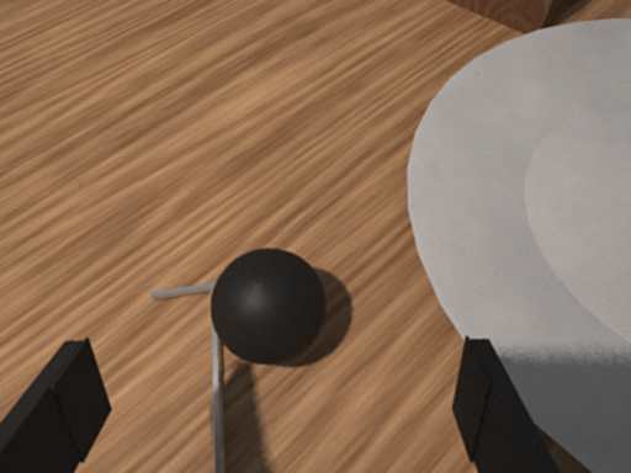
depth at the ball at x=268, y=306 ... 5 inches.
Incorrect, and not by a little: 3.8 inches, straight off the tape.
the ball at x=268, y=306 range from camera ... 3.8 inches.
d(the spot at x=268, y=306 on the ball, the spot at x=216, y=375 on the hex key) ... 1.3 inches.
